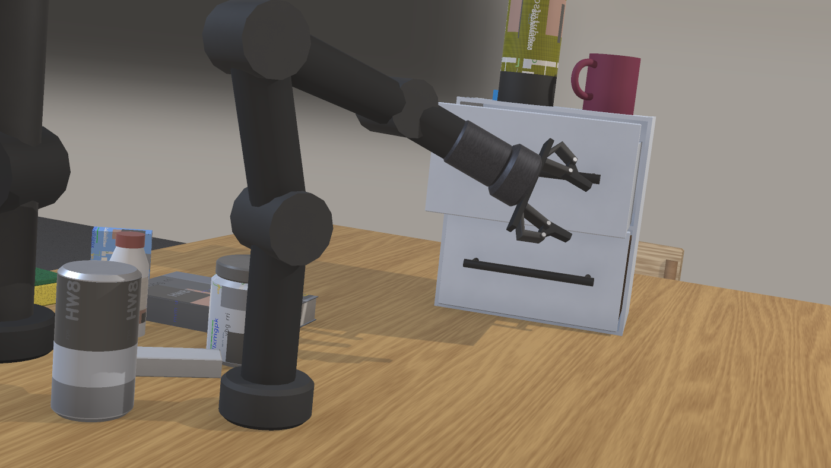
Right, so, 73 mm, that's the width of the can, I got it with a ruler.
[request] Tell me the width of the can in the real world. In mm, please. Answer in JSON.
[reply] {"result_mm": 73}
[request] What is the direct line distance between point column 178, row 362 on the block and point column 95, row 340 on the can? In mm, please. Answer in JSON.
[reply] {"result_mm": 174}
